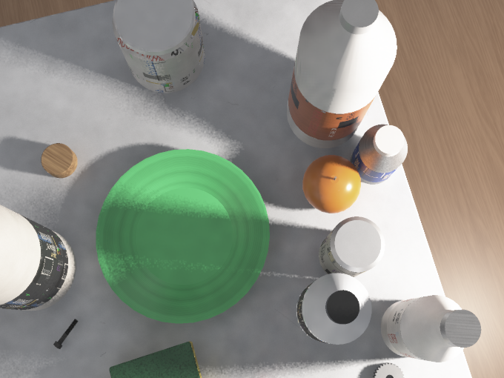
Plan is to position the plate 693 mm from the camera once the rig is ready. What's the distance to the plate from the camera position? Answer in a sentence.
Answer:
The plate sits about 875 mm away.
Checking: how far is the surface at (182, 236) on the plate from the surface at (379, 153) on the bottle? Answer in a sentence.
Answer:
The distance is about 241 mm.
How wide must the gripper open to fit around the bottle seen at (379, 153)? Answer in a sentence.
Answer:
That'd be about 48 mm.
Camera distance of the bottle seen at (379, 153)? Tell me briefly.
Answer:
Close to 809 mm.
